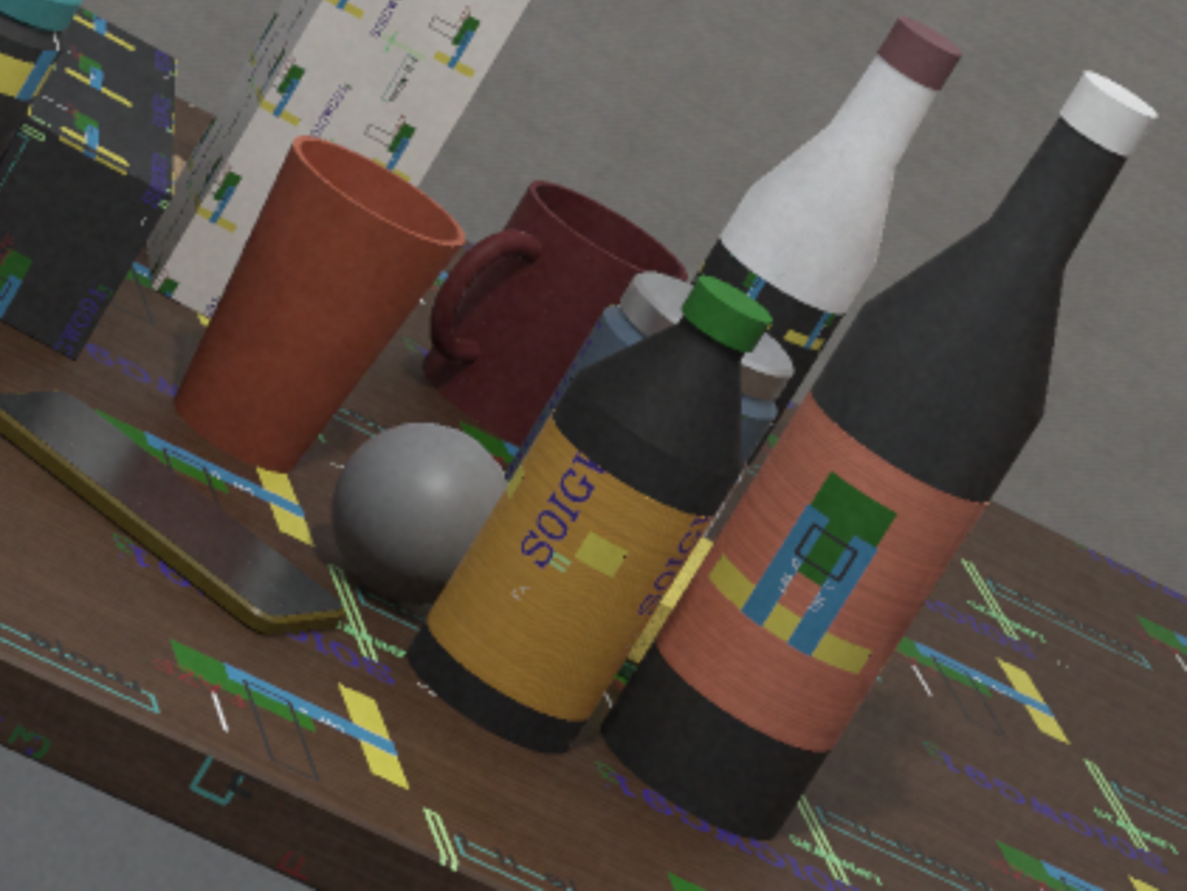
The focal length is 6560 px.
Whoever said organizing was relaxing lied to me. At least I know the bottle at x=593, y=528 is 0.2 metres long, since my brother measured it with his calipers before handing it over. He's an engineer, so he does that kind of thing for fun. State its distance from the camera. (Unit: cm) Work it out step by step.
True span = 20.0 cm (your figure)
Edge pixels: (473, 722), (740, 290)
Apparent span = √((740 - 473)² + (722 - 290)²) = 508 px
Depth = focal length × true span / apparent span = 6560 × 20.0 / 508 = 258.3 cm
